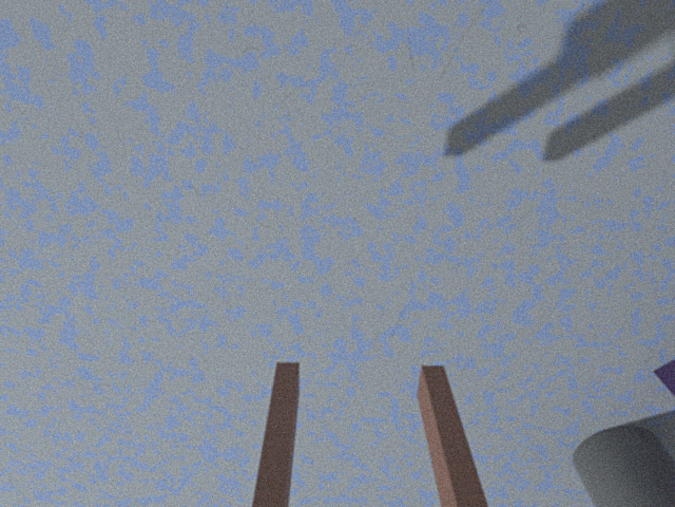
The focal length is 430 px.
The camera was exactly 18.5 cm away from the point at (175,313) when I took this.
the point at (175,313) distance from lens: 18.5 cm
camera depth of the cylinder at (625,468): 19.5 cm
